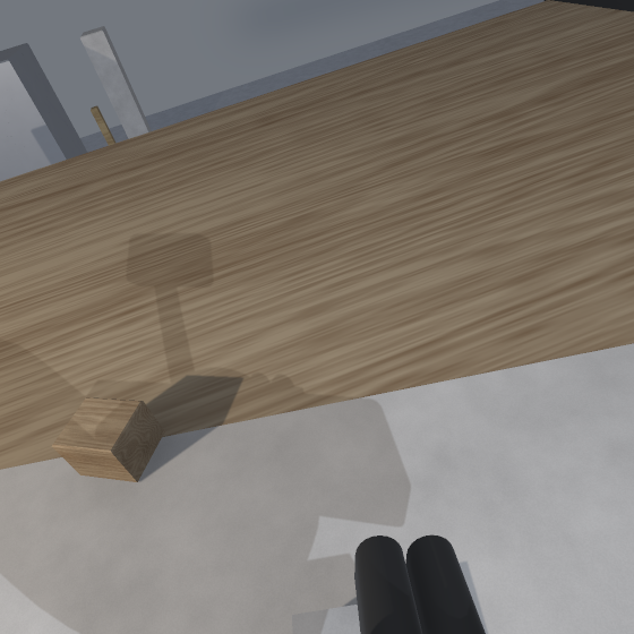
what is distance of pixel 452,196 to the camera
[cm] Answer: around 47.6 centimetres
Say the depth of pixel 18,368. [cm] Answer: around 42.5 centimetres
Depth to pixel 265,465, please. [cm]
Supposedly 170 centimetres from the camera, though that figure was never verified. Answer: around 29.4 centimetres
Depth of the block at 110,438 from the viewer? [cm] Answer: around 29.1 centimetres
